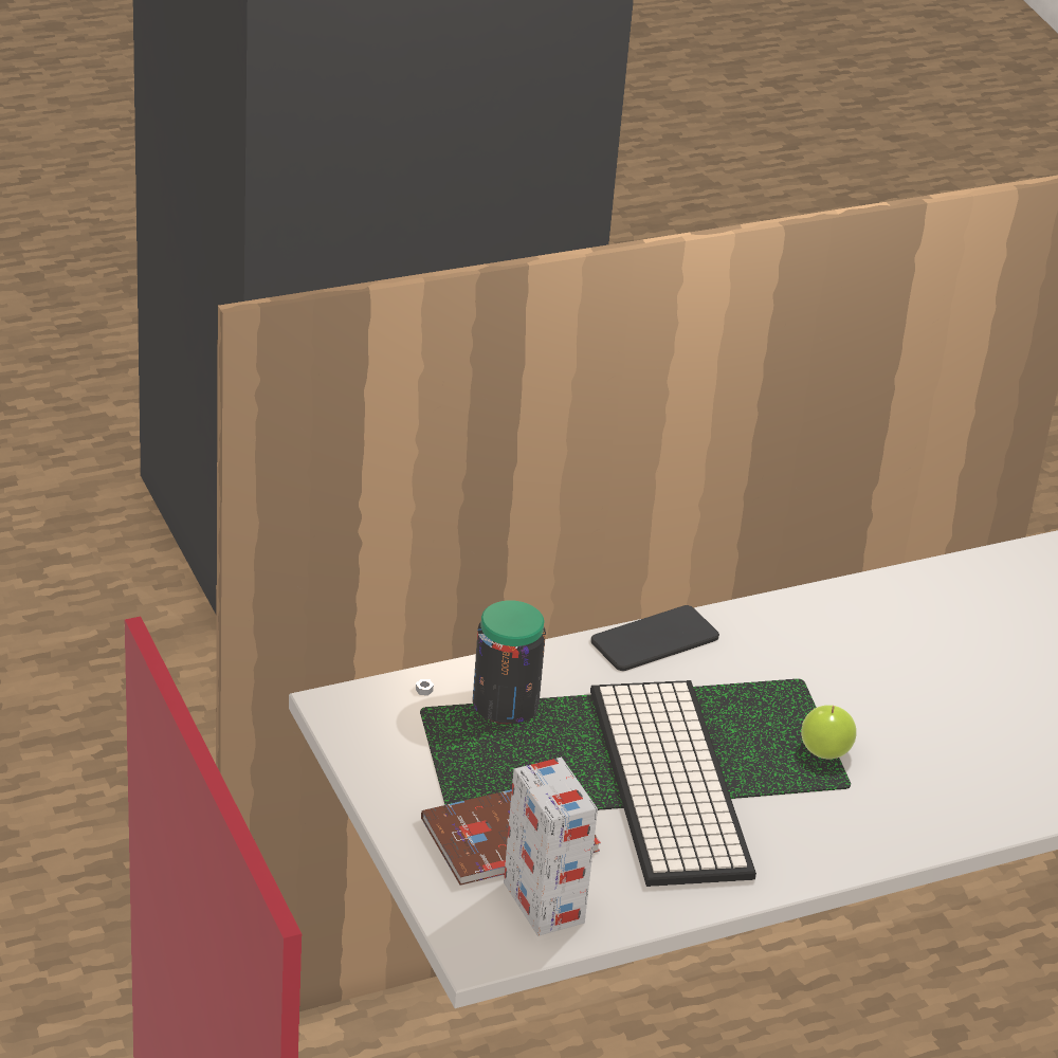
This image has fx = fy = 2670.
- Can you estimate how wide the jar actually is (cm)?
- approximately 8 cm
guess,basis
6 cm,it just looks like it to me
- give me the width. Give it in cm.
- approximately 8 cm
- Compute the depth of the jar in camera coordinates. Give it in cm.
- approximately 325 cm
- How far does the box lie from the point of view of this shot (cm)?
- approximately 294 cm
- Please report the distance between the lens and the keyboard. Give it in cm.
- approximately 322 cm
